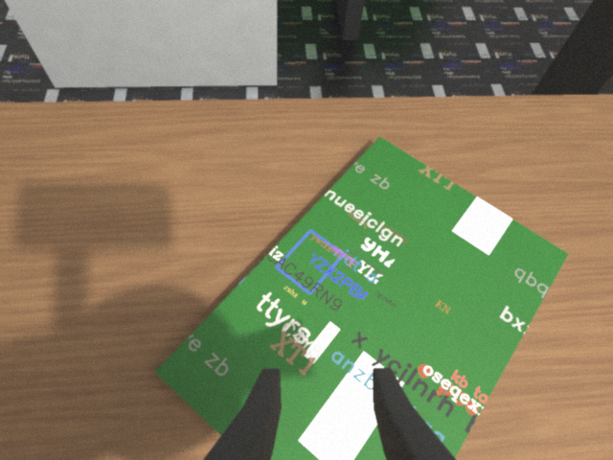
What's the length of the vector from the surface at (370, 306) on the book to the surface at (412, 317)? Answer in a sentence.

A straight line from the surface at (370, 306) on the book to the surface at (412, 317) would be 2.6 centimetres long.

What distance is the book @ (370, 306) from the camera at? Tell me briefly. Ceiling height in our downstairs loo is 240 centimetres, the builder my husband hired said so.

The camera is separated from the book @ (370, 306) by 27.1 centimetres.

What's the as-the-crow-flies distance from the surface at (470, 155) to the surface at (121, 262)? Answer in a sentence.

Taking depth into account, the surface at (470, 155) and the surface at (121, 262) are 27.3 centimetres apart.

